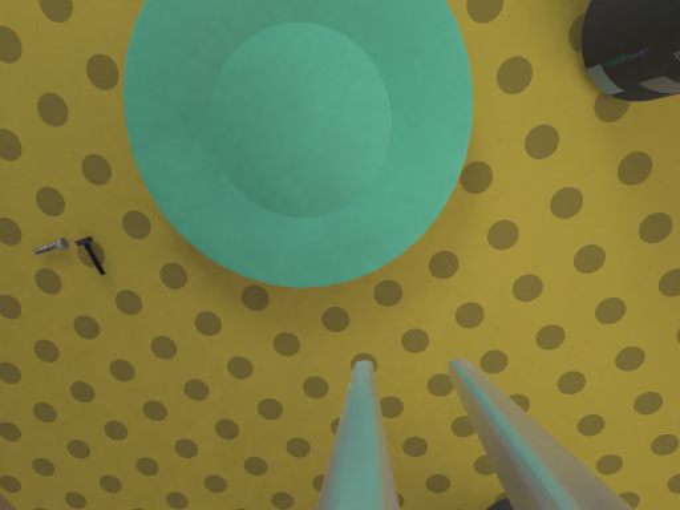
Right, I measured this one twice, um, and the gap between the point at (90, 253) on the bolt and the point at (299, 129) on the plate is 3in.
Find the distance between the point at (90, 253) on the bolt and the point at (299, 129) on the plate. 3in
